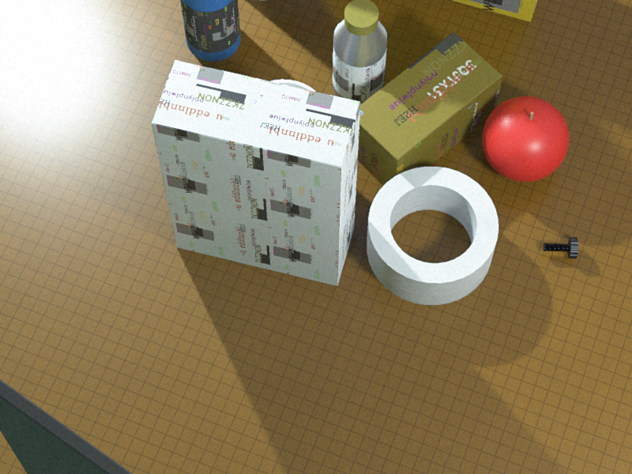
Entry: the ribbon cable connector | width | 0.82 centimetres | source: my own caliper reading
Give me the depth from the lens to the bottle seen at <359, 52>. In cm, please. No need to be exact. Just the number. 129
